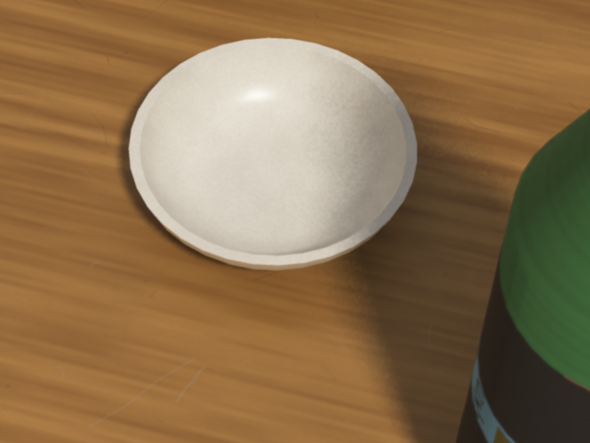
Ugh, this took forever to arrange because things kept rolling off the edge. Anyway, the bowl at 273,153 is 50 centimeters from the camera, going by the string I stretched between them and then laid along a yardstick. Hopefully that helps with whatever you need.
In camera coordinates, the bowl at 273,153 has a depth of 50 centimeters.
